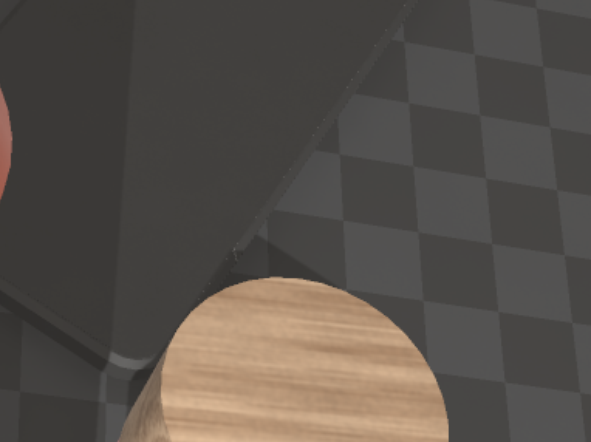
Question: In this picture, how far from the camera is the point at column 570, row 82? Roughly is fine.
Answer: approximately 58 cm

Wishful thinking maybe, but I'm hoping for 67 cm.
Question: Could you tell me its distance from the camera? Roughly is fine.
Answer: approximately 58 cm

